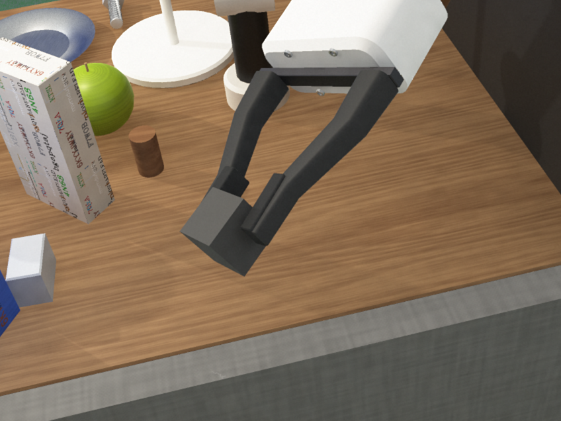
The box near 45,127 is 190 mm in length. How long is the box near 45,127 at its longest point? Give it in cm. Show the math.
Actual span ≈ 19.0 cm (as stated)
So the length is 19.0 cm.
